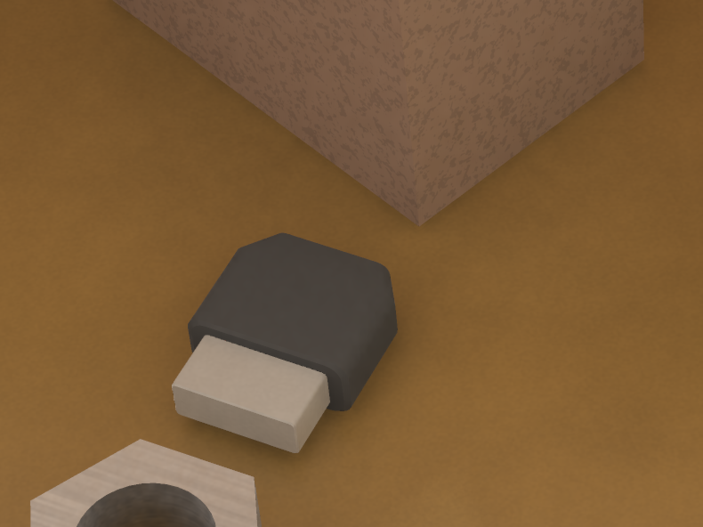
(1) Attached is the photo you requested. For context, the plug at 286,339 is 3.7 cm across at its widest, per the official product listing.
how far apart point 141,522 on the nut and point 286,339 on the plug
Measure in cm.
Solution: ~4.9 cm
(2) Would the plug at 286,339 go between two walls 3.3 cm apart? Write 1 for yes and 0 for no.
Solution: 0
